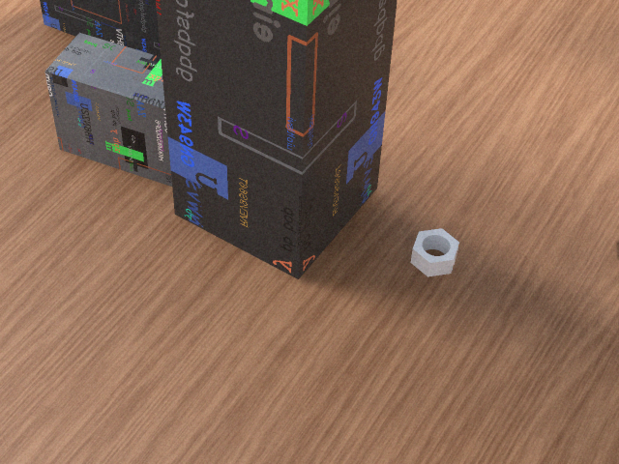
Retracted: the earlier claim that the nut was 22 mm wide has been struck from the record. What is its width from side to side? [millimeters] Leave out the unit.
19
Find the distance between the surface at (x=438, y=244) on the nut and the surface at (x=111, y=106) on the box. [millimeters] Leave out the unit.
165
